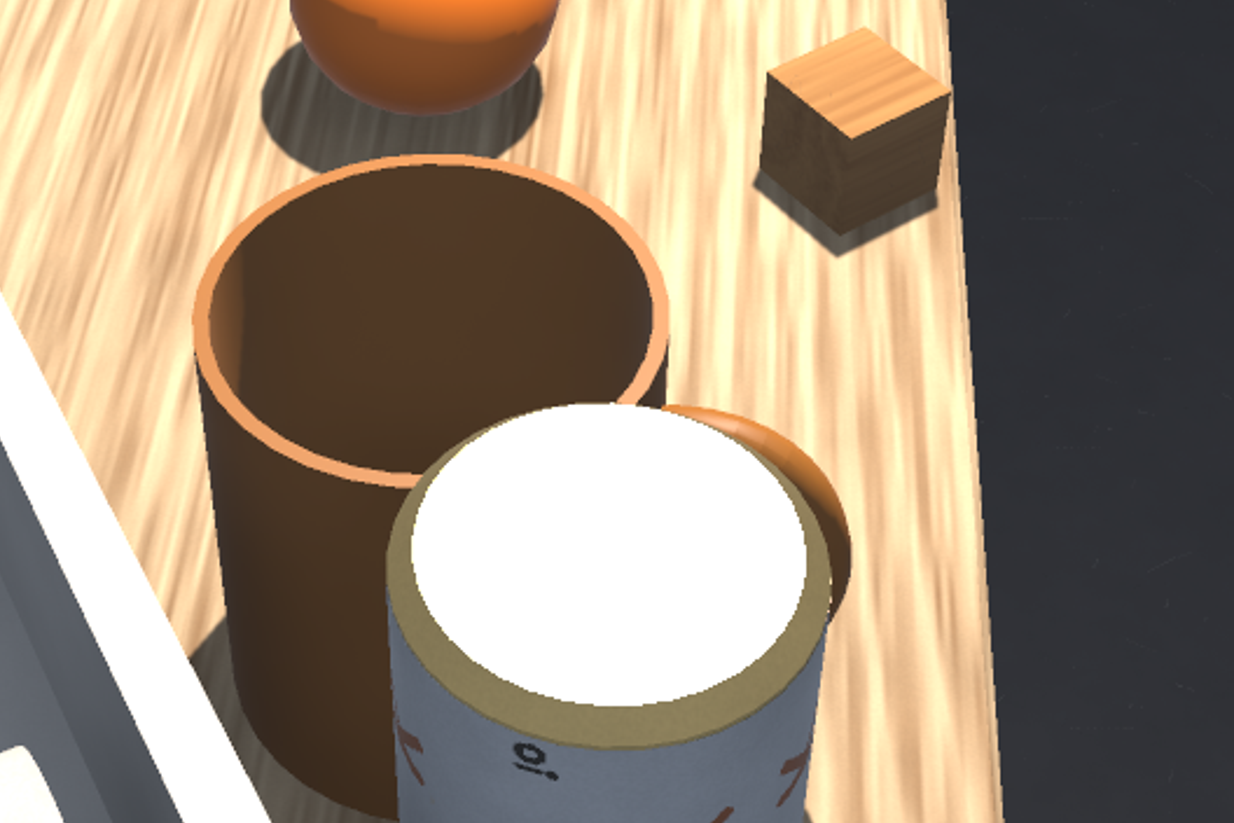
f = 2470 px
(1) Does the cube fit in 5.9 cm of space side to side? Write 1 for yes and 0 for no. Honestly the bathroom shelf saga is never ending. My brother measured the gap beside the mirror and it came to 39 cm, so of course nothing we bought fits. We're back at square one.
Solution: 1.
